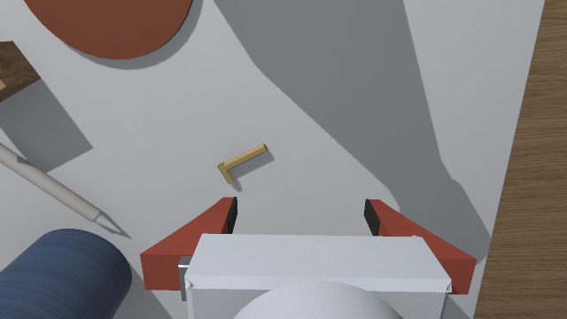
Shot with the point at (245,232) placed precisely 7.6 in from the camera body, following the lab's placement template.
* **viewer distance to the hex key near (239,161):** 6.7 in
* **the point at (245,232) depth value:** 7.6 in
